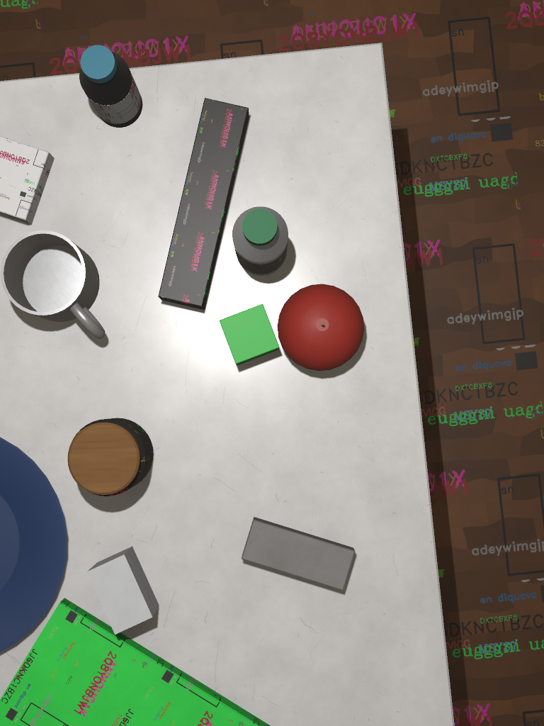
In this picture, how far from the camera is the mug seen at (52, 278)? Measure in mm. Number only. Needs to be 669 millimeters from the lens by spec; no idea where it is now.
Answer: 1083
